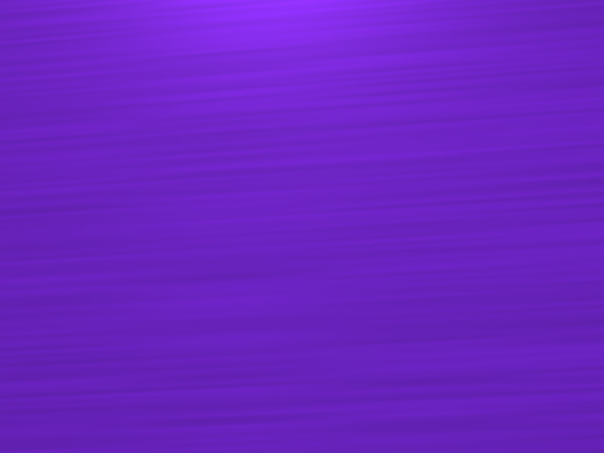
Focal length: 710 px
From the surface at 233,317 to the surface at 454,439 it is 4.7 centimeters.
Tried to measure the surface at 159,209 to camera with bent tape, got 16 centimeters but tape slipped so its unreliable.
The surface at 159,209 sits 14.6 centimeters from the camera.
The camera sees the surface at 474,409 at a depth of 13.3 centimeters.
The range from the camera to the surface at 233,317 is 14.1 centimeters.
